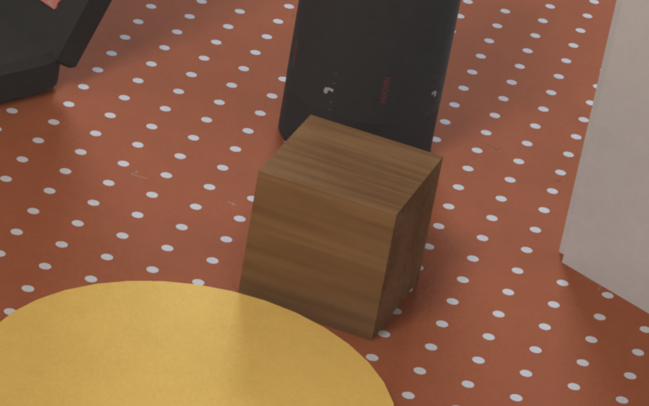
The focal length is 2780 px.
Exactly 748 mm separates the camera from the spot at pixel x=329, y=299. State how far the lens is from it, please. 748 mm
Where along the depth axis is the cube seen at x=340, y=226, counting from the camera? 737 mm
